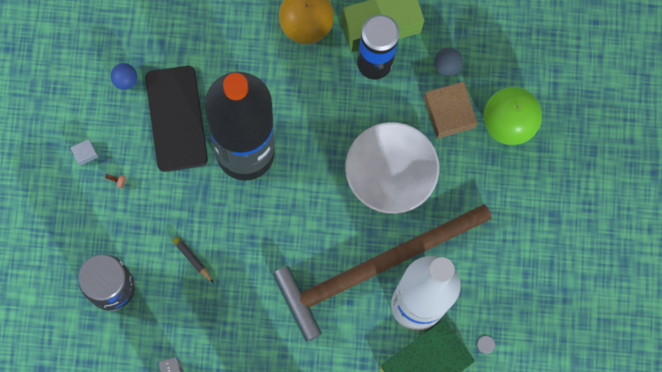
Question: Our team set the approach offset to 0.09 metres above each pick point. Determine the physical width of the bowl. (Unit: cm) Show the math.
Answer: Depth ~ 176.4 cm
Opposite edges: (345, 167), (438, 167)
Size in the image = 438 - 345 = 93 px
Focal length ~ 1200 px
Physical size = depth * size in the image / focal length = 176.4 * 93 / 1200 = 13.7 cm
